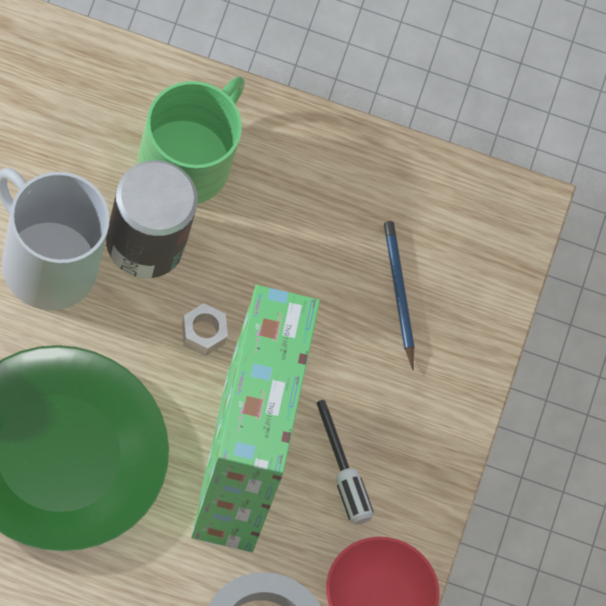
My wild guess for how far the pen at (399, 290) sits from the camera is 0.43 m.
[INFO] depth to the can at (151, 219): 3.79 m.
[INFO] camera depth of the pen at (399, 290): 3.89 m.
